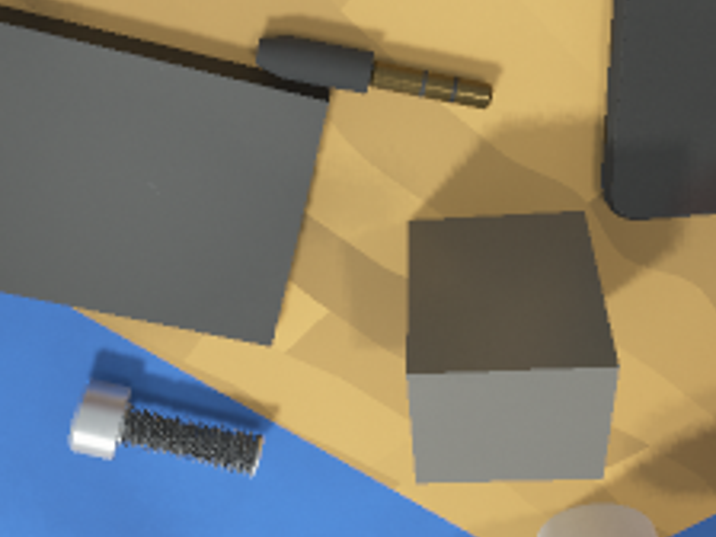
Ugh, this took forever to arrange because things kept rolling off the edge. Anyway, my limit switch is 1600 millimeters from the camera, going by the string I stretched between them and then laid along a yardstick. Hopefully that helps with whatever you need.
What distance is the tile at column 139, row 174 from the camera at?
I'd estimate 241 millimeters.
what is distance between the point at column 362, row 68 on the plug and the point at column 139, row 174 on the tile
My estimate is 66 millimeters.
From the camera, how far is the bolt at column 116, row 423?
I'd estimate 284 millimeters.
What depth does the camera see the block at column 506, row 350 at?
Its depth is about 211 millimeters.
